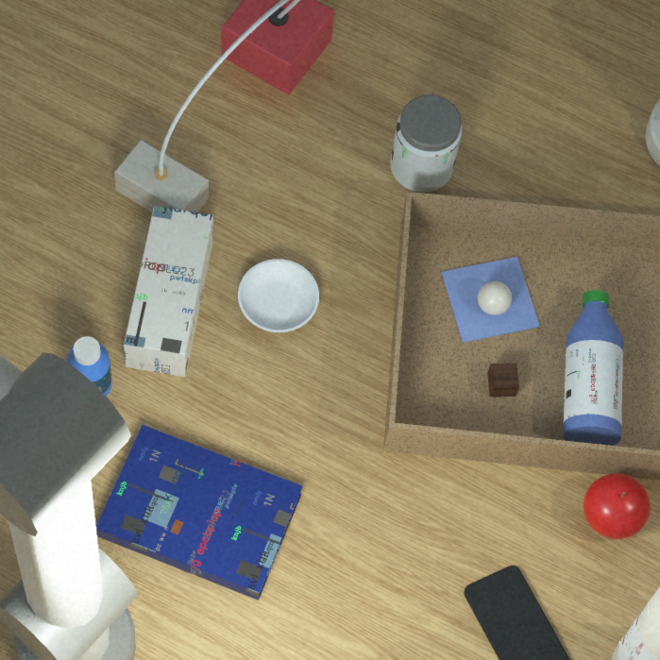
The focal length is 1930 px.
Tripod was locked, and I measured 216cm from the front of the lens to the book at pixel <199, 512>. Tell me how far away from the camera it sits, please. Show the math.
Distance from the camera ≈ 216.0 cm (from the question)
So the depth is 216.0 cm.
